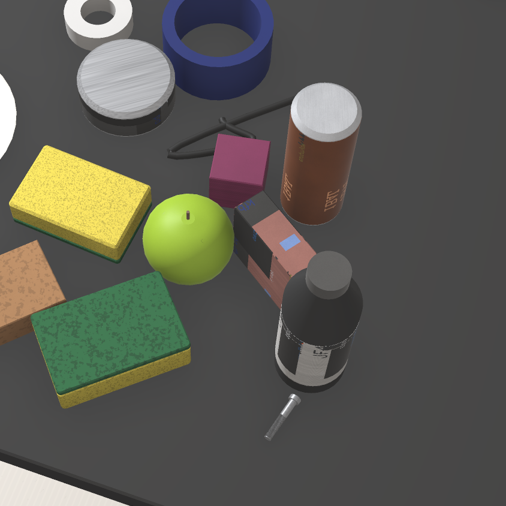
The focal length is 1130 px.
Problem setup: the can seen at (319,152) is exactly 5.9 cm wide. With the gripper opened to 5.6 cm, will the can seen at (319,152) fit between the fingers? no
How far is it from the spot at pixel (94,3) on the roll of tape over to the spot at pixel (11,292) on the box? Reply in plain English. I get 35.9 cm.
